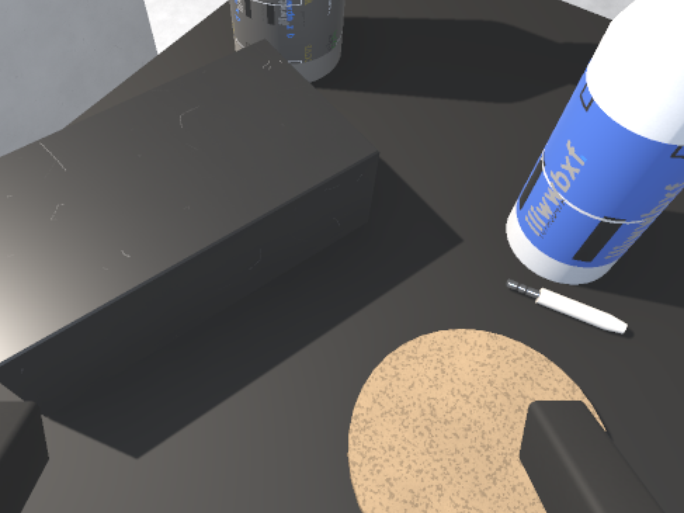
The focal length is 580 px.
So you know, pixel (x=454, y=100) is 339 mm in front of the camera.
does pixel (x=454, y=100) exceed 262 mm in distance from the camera yes
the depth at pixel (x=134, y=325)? roughly 223 mm
